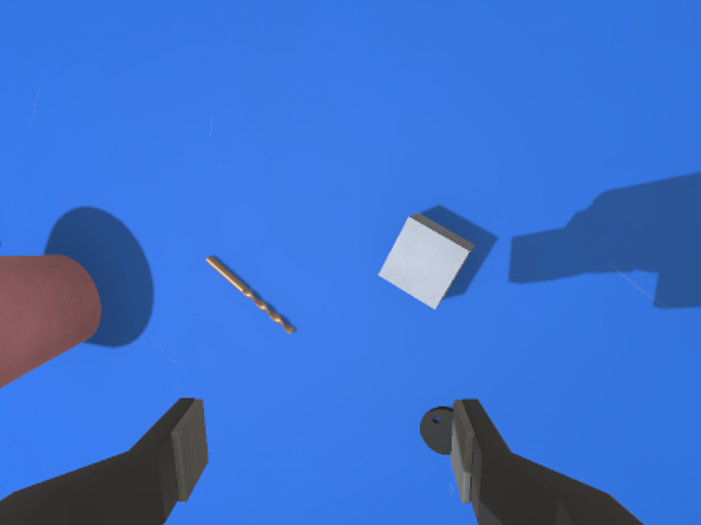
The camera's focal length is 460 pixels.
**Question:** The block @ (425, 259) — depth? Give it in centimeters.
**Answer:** 19.4 centimetres.

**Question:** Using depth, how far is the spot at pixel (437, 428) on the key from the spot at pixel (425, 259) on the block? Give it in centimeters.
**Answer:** 8.9 centimetres.

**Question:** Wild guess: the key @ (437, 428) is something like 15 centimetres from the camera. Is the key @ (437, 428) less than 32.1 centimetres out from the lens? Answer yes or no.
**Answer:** Yes.

